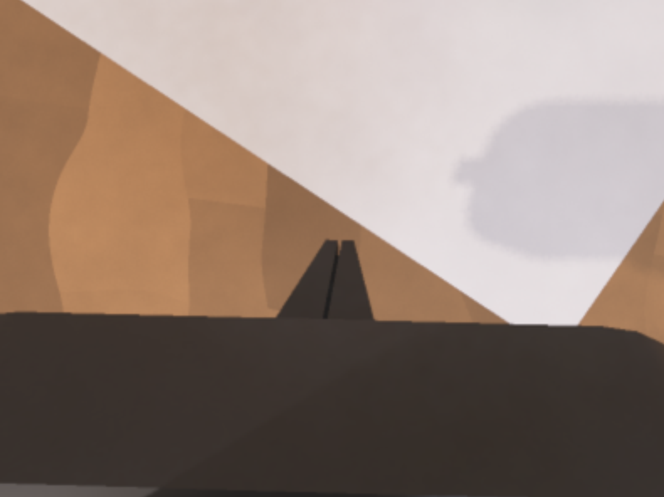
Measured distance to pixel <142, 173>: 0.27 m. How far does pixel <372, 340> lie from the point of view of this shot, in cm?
8.3
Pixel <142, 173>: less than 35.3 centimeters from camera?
yes
